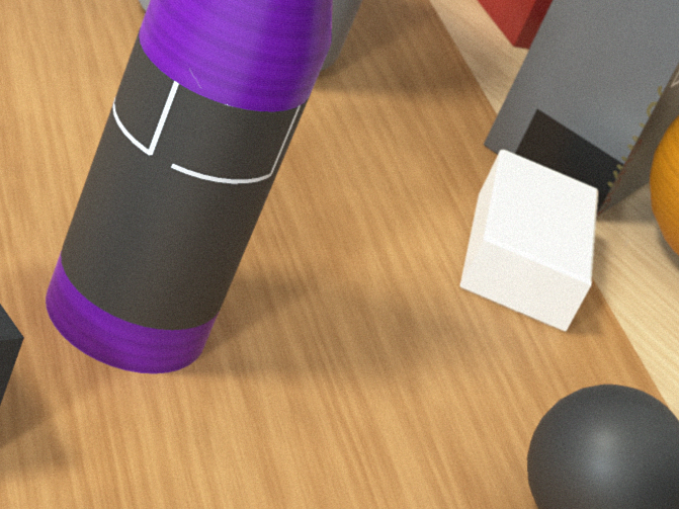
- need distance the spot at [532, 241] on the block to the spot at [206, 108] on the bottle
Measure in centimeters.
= 16.4
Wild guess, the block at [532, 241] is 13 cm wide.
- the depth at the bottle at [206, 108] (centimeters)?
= 41.1
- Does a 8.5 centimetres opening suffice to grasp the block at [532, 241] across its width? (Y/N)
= Y.
